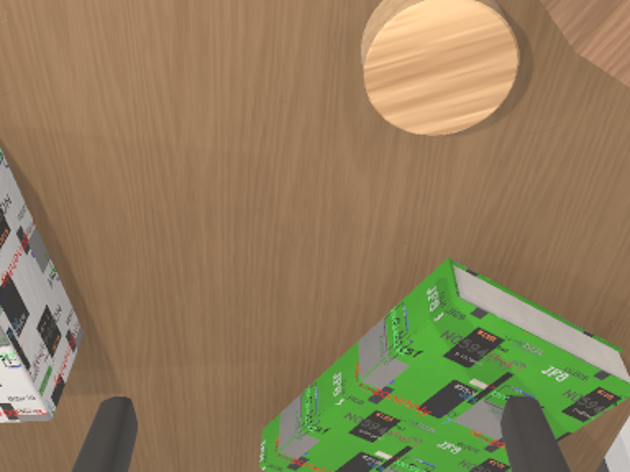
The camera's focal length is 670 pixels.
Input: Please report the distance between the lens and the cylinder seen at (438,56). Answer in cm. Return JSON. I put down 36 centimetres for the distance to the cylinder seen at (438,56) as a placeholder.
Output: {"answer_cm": 22.6}
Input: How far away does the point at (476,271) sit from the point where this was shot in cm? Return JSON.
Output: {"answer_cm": 32.3}
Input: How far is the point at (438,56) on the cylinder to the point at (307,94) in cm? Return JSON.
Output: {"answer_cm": 5.7}
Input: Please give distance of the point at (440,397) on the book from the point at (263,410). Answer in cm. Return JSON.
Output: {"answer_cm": 11}
